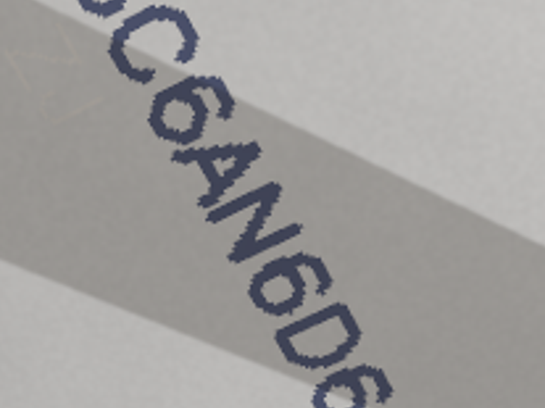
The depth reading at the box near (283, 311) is 11 cm.
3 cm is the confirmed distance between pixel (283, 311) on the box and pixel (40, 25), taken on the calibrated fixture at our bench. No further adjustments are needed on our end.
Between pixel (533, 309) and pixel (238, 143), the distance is 3 cm.
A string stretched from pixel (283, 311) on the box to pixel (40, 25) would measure 3 cm.
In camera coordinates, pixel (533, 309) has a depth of 11 cm.
